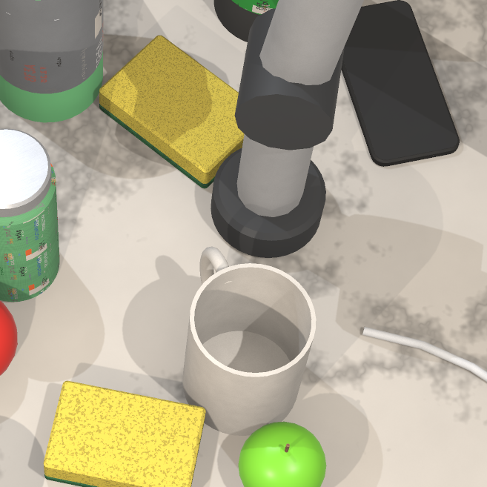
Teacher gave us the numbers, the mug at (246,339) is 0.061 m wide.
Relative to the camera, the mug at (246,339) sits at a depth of 0.889 m.
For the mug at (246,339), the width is 0.061 m.
